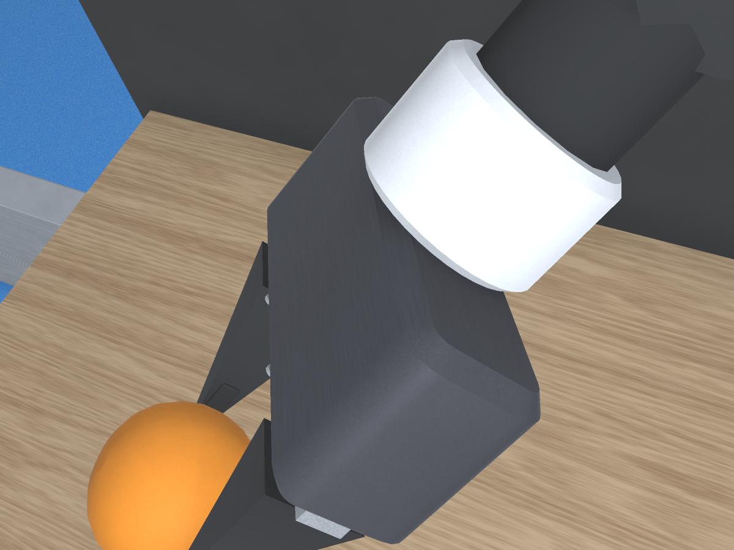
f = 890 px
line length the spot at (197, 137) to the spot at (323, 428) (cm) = 41.2
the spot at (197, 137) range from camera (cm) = 58.5
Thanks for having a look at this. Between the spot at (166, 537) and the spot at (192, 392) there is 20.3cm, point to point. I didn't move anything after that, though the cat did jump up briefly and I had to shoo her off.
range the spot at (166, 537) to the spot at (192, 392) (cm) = 20.3
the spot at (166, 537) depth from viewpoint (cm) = 27.7
